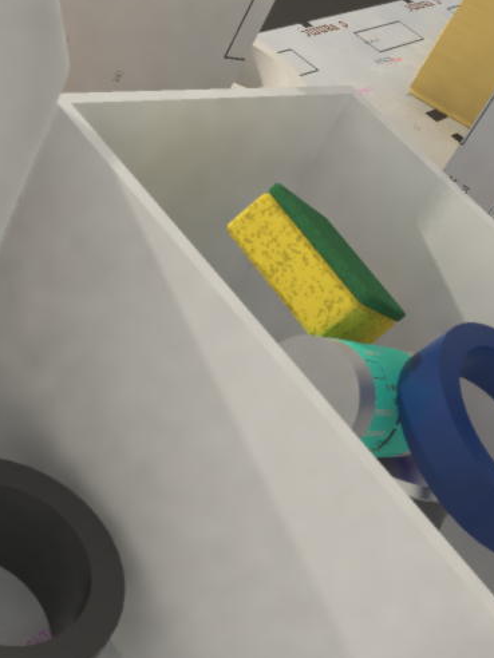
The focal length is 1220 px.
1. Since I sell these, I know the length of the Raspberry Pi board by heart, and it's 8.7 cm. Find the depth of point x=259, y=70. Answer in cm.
94.1 cm.
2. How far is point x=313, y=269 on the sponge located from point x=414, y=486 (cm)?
~11.2 cm
